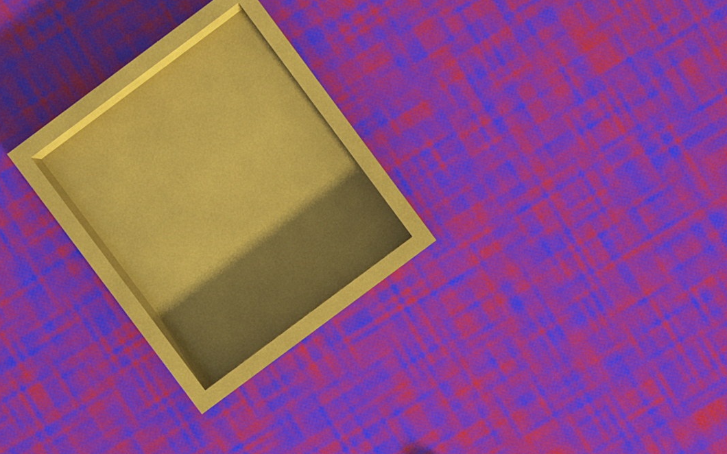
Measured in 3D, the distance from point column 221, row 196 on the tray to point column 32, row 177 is 6.6 cm.
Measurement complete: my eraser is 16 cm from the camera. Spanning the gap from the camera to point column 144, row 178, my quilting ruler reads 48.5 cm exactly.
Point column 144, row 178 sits 48.5 cm from the camera.
